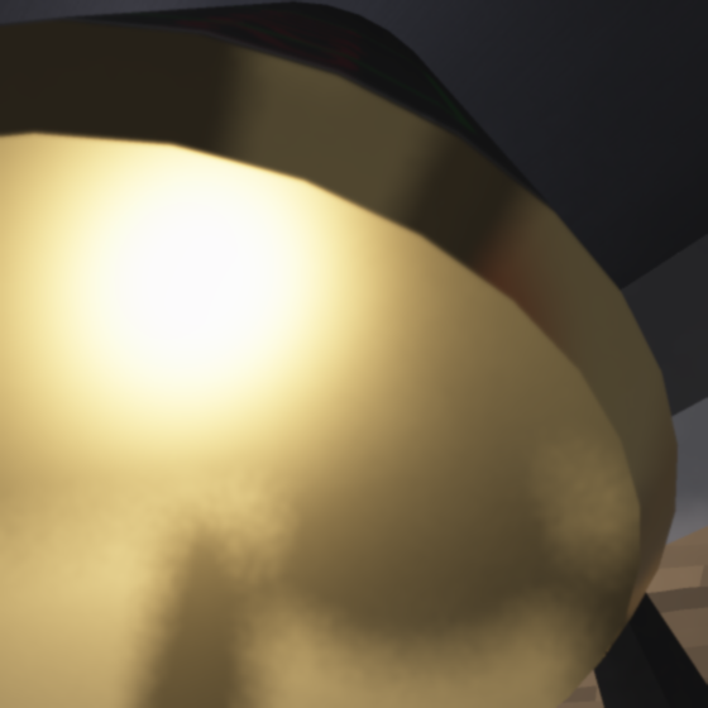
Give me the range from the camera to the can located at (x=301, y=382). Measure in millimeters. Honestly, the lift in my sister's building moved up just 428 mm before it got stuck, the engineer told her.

Approximately 31 mm.

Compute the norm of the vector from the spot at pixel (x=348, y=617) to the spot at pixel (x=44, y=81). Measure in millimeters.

Approximately 38 mm.

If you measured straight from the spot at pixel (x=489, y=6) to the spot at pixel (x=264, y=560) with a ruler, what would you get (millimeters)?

Approximately 118 mm.

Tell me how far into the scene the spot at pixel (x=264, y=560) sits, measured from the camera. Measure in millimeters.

Approximately 38 mm.

